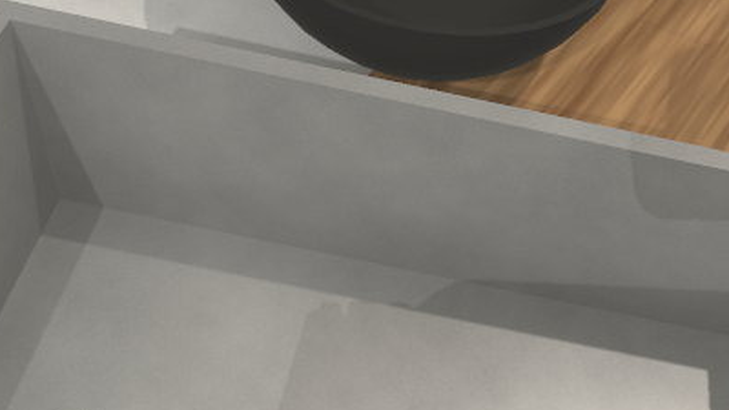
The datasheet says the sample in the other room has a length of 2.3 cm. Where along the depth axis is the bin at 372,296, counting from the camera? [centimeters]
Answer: 27.9 centimetres.
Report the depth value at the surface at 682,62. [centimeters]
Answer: 36.1 centimetres.
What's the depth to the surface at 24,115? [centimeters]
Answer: 25.3 centimetres.
